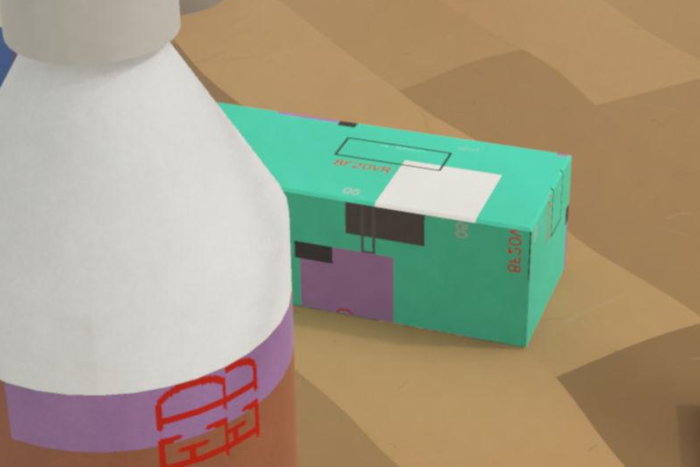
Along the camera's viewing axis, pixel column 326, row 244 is 0.49 m out.
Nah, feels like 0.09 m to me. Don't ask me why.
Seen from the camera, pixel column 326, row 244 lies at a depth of 0.49 m.
